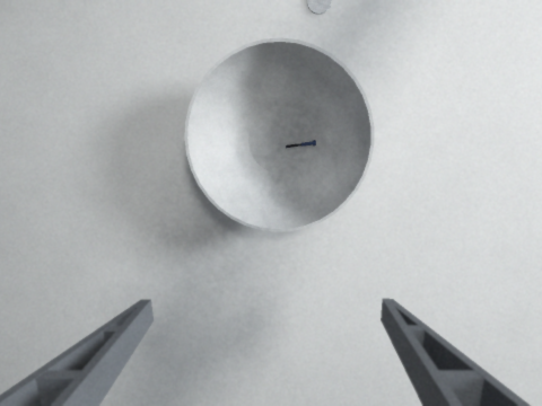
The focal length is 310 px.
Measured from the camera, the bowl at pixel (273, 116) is 0.341 m away.
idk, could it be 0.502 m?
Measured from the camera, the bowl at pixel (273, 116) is 0.341 m away.
